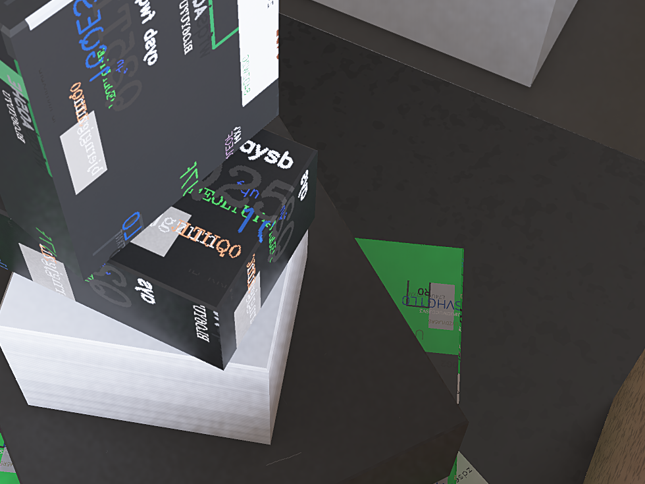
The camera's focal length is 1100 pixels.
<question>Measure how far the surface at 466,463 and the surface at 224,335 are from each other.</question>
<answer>~17.5cm</answer>
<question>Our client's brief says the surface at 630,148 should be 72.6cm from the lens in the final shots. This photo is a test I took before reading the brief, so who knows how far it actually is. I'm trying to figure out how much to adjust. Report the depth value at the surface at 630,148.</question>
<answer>~167.5cm</answer>
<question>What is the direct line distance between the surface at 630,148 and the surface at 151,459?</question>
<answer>~145.1cm</answer>
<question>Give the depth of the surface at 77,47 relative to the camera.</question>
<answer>~21.2cm</answer>
